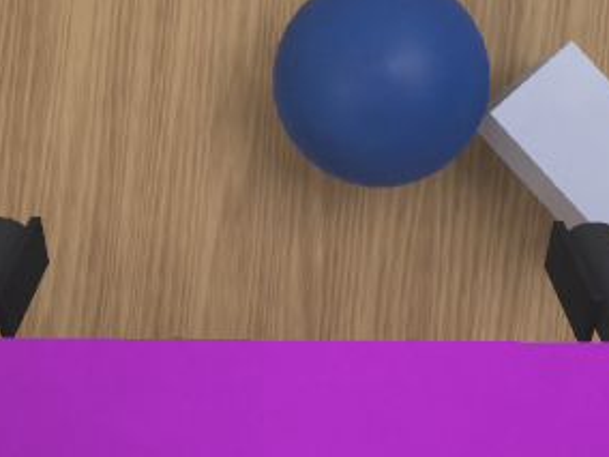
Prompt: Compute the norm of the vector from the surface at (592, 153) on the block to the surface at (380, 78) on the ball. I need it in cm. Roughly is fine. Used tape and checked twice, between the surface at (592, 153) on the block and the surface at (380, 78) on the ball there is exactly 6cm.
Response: 6cm

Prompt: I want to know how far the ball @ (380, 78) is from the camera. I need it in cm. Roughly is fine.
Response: roughly 18cm

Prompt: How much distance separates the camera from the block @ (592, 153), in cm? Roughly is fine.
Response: roughly 20cm

